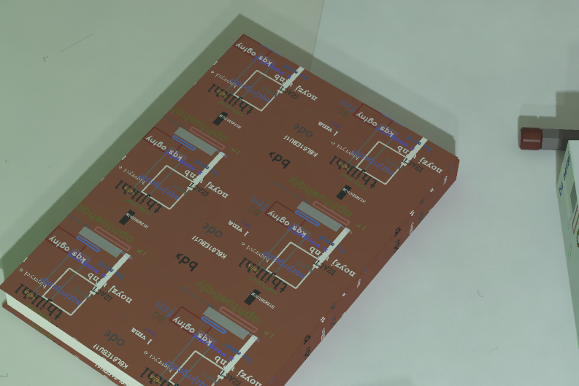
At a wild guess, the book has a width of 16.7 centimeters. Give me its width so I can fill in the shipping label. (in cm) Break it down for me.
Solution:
Distance ≈ 83.0 cm
Opposite edges: (131, 149), (337, 321)
Size in the image = √((337 - 131)² + (321 - 149)²) = 268 px
Focal length ≈ 1870 px
Real size = distance · size in the image / focal length = 83.0 · 268 / 1870 = 11.9 cm
